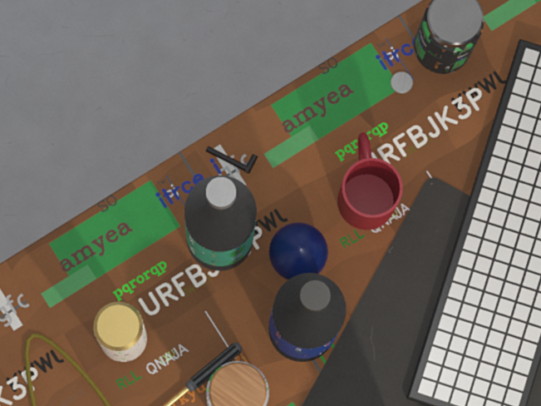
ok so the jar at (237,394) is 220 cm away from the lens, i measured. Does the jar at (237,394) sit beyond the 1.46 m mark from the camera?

Yes

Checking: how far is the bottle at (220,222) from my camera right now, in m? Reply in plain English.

The distance from the camera to the bottle at (220,222) is 2.11 m.

